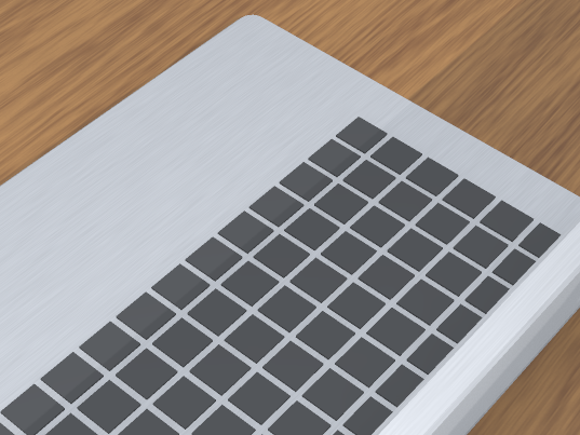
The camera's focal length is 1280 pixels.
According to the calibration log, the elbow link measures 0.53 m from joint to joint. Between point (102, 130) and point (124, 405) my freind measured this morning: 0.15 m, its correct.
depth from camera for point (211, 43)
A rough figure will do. The camera is 0.62 m from point (211, 43).
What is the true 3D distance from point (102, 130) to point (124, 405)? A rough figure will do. Straight line: 0.15 m.
